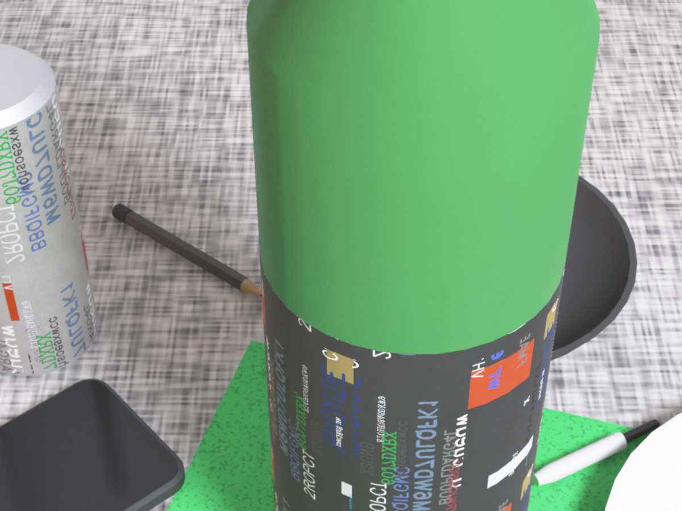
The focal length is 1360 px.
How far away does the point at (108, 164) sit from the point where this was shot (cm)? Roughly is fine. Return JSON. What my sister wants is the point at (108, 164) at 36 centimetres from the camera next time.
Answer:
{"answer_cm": 66}
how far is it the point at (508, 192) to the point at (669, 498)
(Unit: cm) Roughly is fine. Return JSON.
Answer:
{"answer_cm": 22}
